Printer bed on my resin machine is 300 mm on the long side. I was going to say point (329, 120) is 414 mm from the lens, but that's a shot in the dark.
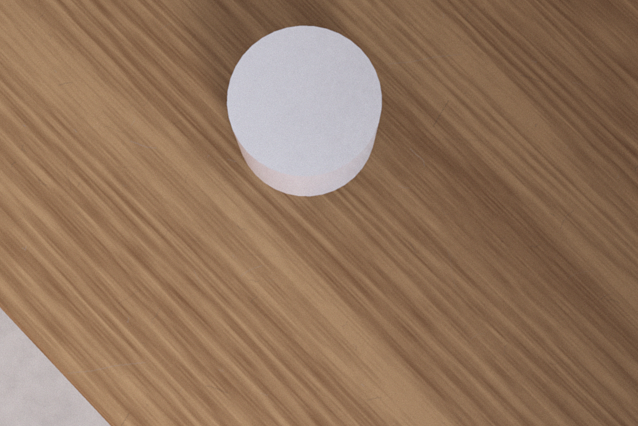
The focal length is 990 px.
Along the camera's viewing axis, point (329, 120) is 345 mm out.
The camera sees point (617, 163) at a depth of 386 mm.
